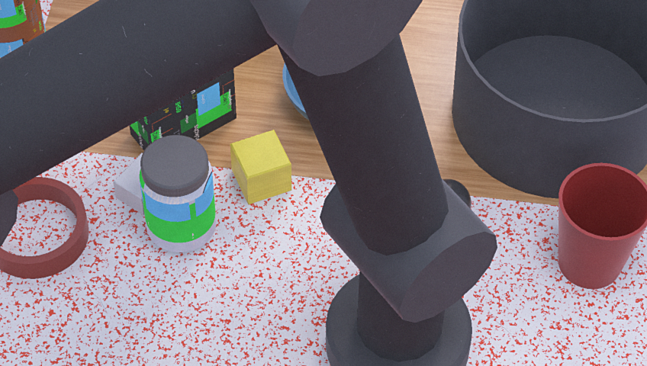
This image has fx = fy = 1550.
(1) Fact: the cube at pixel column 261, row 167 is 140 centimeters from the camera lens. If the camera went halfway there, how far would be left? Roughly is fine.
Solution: 70 centimeters.
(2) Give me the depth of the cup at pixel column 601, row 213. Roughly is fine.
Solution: ~138 centimeters.
